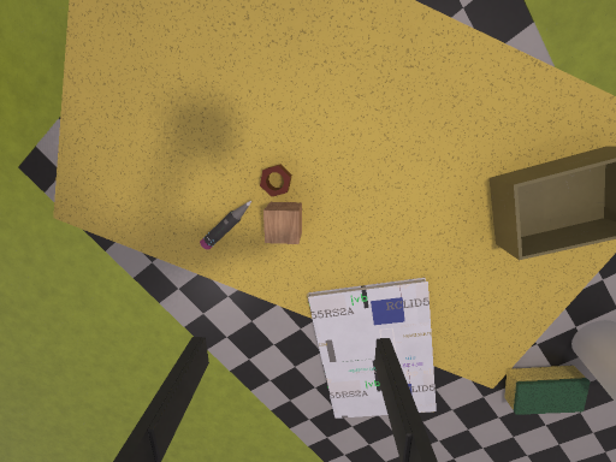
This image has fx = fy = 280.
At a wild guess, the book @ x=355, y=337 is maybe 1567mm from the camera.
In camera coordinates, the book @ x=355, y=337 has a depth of 385mm.
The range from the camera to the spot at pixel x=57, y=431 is 1690mm.
